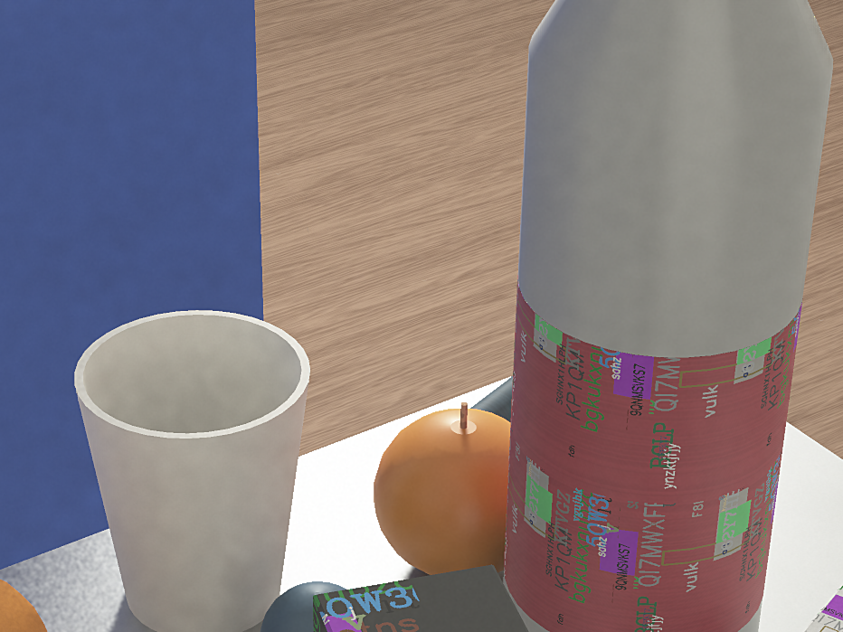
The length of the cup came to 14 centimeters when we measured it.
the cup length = 14 centimeters
